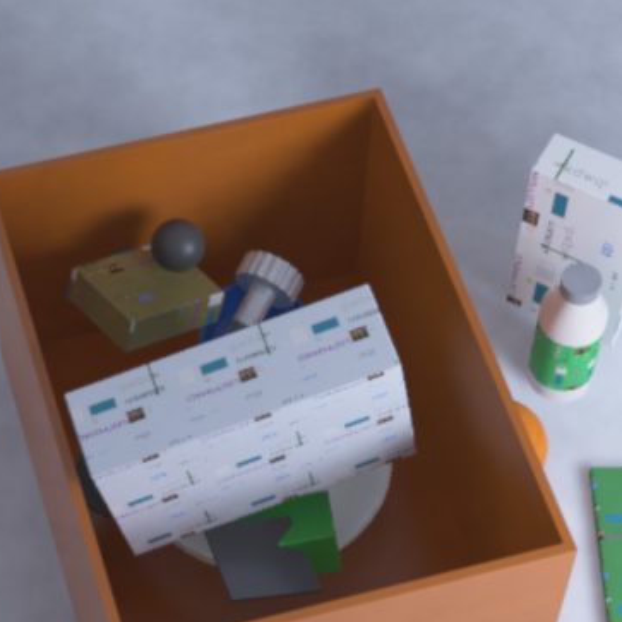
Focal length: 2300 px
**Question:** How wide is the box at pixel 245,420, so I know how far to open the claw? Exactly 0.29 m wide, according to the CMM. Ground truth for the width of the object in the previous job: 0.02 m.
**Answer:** 0.29 m wide.

